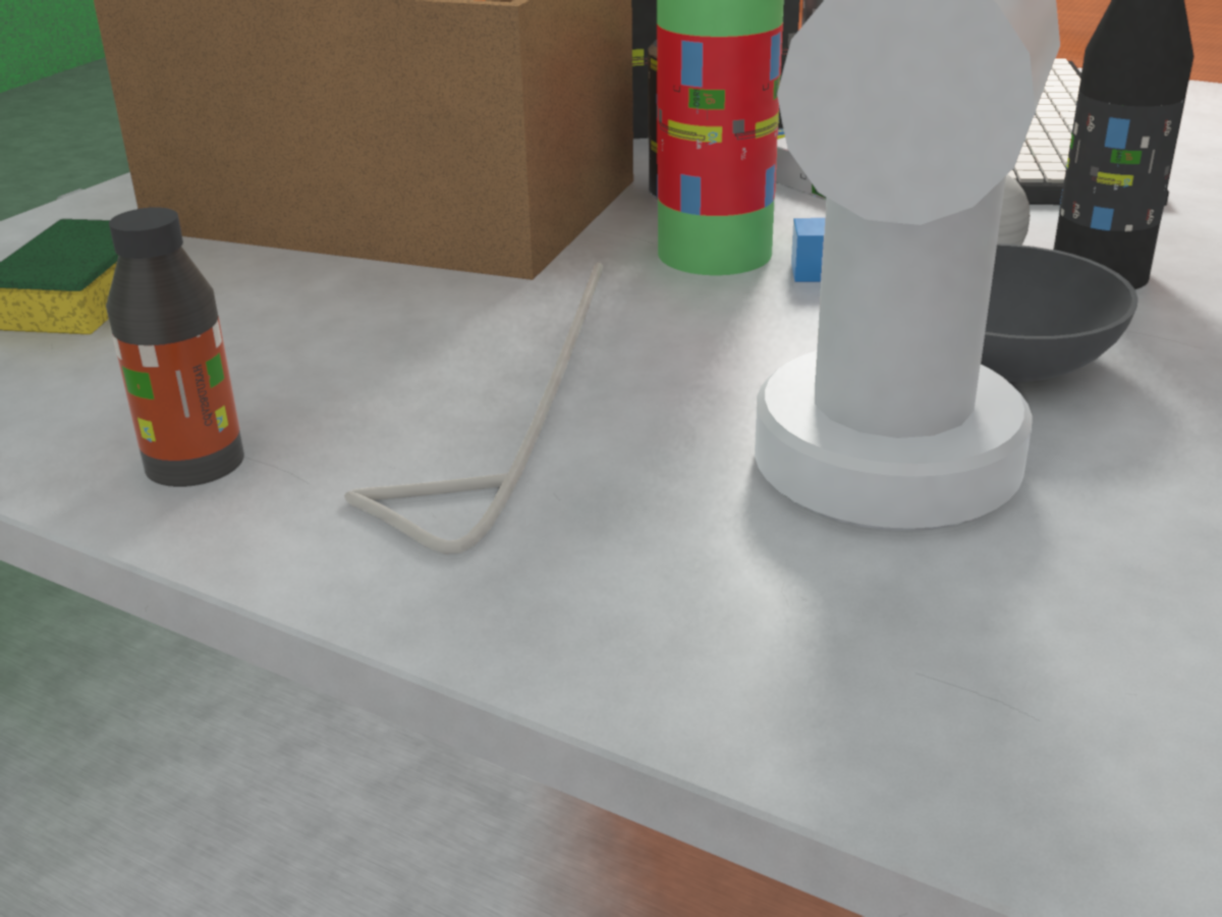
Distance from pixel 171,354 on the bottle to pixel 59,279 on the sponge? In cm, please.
21.9 cm.

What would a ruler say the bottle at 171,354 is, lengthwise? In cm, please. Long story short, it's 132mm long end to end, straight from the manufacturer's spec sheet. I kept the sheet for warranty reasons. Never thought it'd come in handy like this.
13.2 cm.

